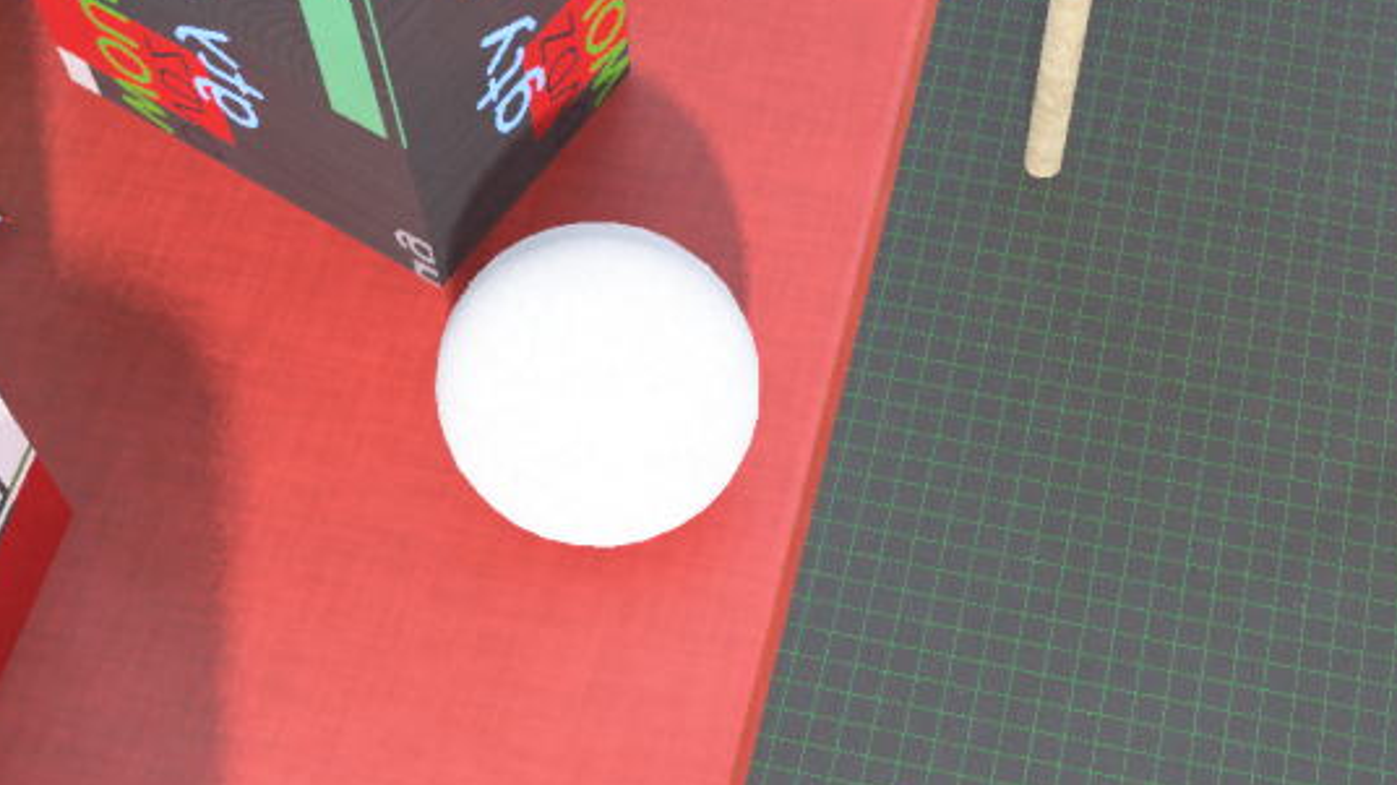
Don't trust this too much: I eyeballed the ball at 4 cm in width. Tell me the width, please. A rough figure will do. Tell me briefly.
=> The physical width of the ball comes out to 5 cm.
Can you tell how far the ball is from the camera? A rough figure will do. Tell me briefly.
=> The distance from the camera to the ball is 33 cm.
